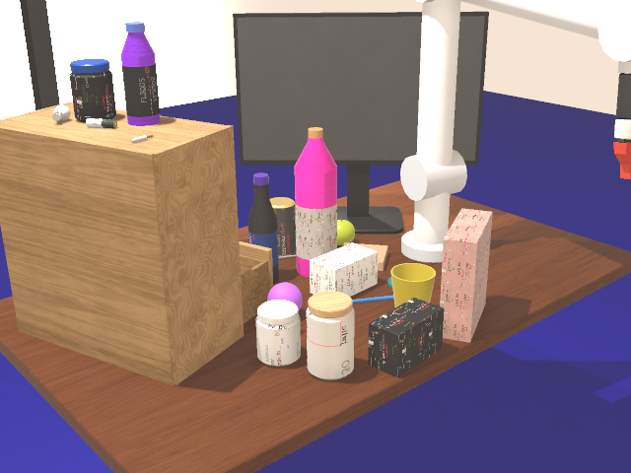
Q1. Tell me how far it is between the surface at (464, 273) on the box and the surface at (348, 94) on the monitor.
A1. 65 cm

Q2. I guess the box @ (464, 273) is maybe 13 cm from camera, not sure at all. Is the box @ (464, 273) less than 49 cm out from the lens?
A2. no

